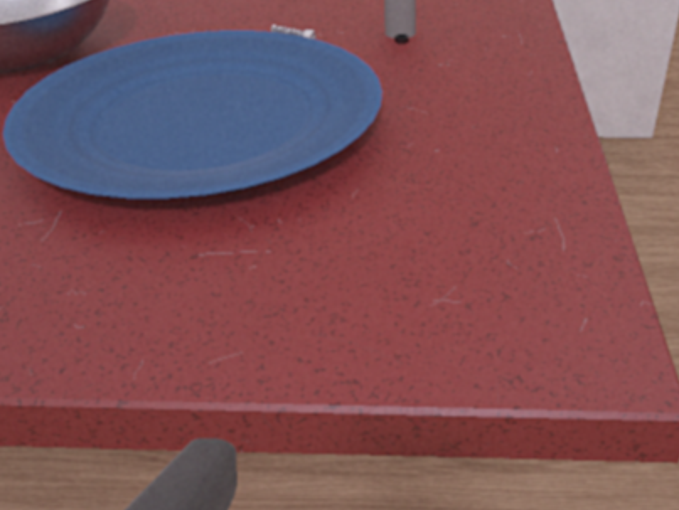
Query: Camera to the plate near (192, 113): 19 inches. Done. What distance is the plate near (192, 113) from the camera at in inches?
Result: 19 inches.
